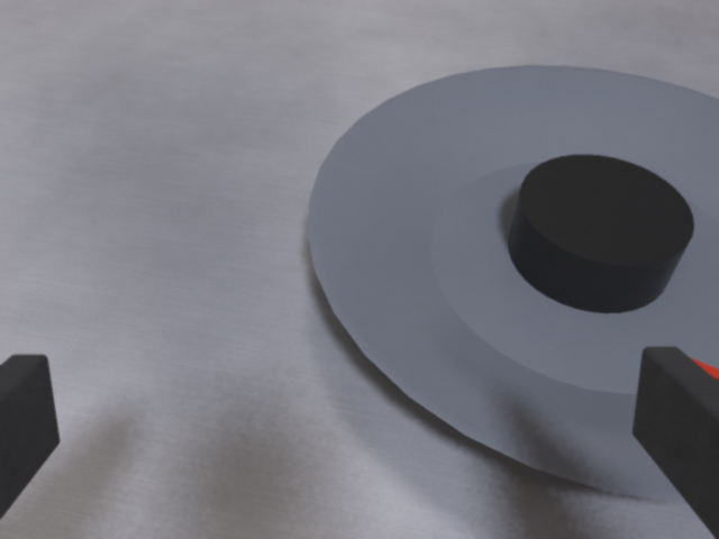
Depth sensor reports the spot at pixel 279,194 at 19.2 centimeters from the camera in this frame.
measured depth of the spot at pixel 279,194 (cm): 19.2
